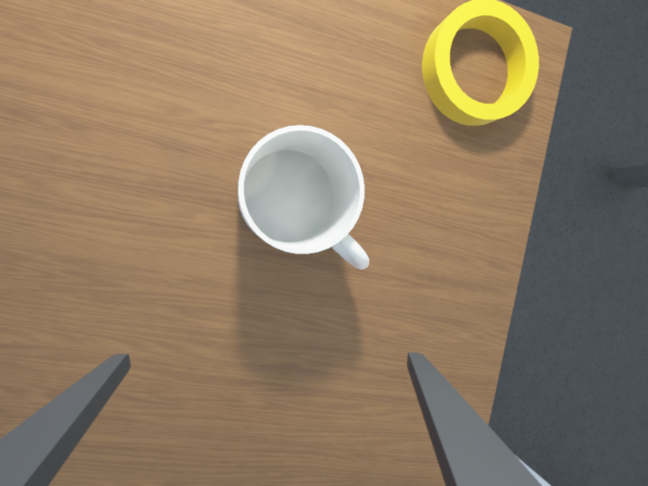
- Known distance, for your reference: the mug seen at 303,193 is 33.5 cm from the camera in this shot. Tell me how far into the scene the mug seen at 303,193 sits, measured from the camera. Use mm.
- 335 millimetres
